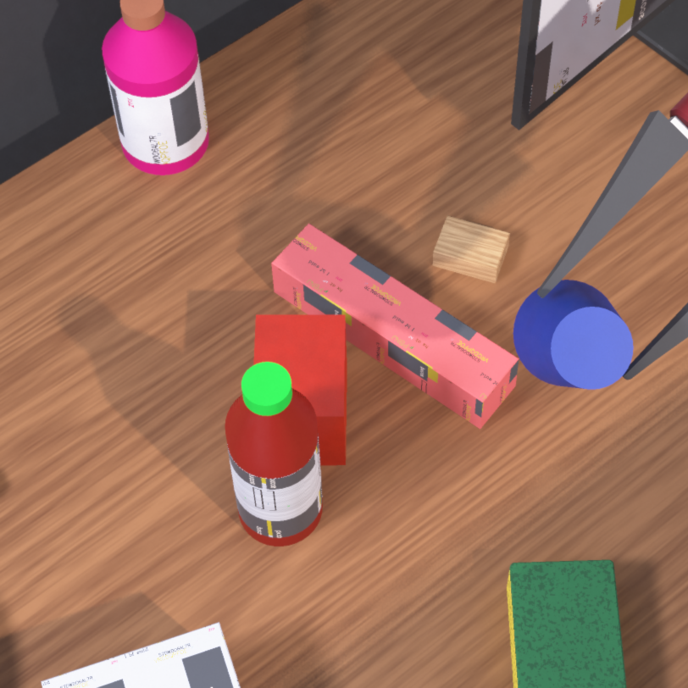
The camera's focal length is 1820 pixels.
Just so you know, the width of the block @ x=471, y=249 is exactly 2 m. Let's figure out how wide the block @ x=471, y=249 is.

That 2 m doesn't fit this picture. I'd estimate 2 inches.

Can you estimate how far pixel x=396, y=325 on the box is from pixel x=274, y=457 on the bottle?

Just about 7 inches.

